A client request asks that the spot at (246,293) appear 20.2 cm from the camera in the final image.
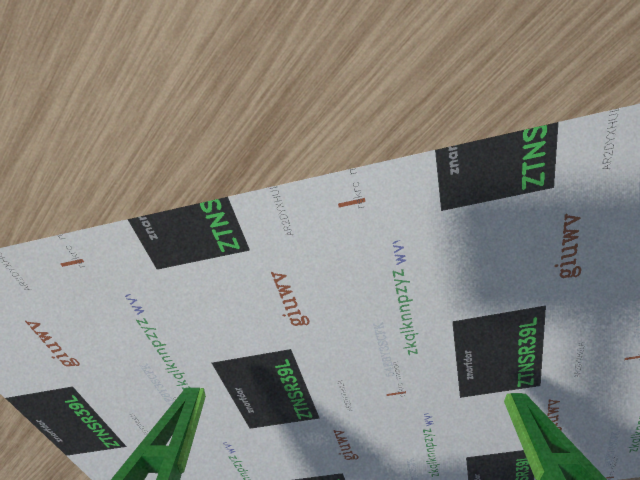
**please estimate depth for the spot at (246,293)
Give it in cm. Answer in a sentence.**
The z-distance from the camera to the spot at (246,293) is 15.3 cm.

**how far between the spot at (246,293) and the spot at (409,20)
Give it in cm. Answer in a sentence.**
The vector from the spot at (246,293) to the spot at (409,20) has a length of 10.1 cm.

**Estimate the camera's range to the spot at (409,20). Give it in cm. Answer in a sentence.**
In camera coordinates, the spot at (409,20) has a depth of 10.4 cm.

